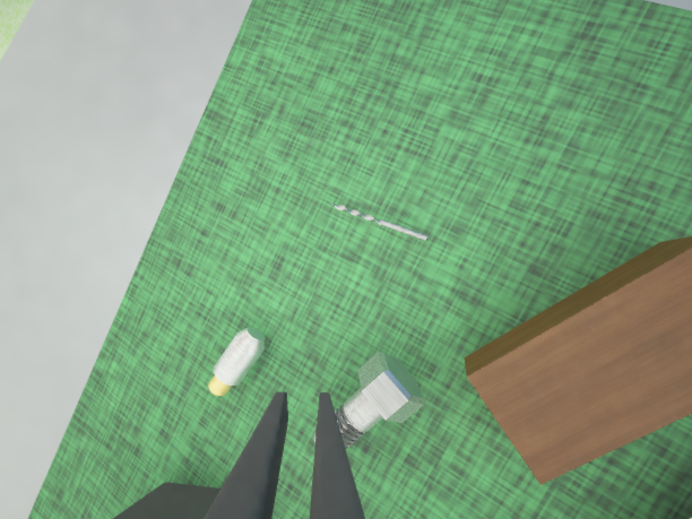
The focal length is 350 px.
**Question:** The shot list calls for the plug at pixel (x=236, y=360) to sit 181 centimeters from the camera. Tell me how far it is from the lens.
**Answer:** about 21 centimeters

